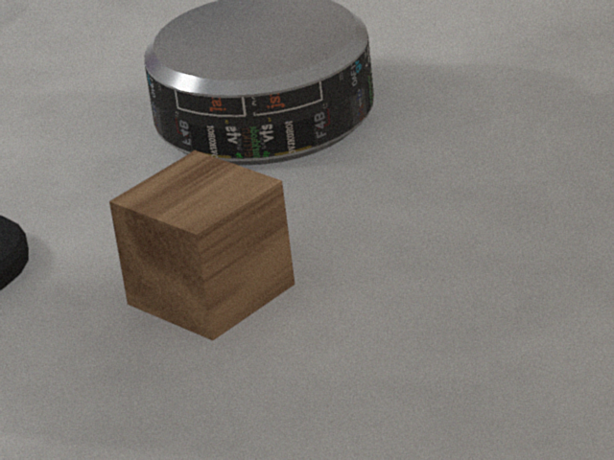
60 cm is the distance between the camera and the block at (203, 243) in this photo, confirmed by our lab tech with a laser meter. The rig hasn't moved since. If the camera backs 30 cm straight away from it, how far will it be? That would be 90 cm.
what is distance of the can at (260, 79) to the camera The can at (260, 79) sits 69.7 cm from the camera.
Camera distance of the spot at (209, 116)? In camera coordinates, the spot at (209, 116) has a depth of 70.4 cm.
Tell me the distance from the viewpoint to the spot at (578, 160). The spot at (578, 160) is at a depth of 69.4 cm.
